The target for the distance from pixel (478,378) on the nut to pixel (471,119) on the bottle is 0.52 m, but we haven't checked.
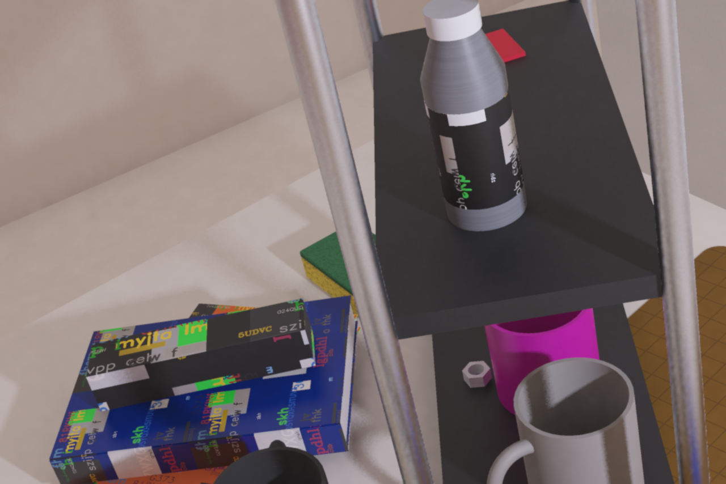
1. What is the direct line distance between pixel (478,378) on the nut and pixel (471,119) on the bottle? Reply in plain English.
They're about 0.346 m apart.
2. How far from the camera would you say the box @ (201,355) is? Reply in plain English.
It's about 0.982 m away.
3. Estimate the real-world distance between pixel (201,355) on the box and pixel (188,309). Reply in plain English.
About 0.2 m, straight-line.
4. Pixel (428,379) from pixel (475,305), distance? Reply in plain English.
Just about 0.37 m.
